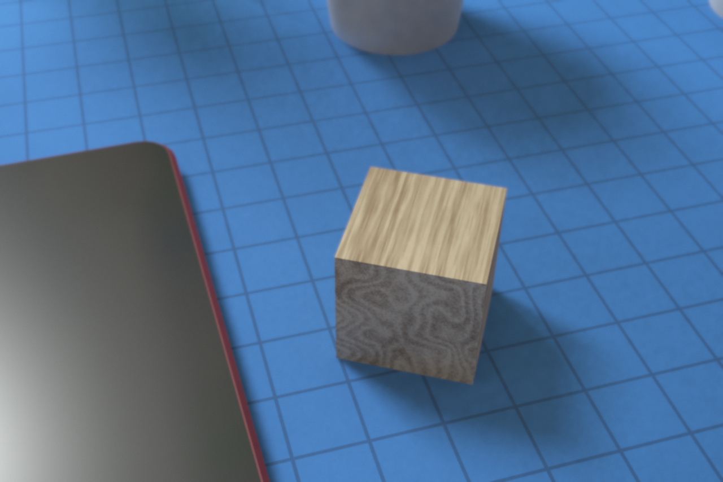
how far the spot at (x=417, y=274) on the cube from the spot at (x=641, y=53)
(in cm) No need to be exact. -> 18 centimetres.
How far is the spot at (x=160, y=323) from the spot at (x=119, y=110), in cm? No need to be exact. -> 11 centimetres.
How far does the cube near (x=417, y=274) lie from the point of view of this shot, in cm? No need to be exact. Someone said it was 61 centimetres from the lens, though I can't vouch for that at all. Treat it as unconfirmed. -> 21 centimetres.
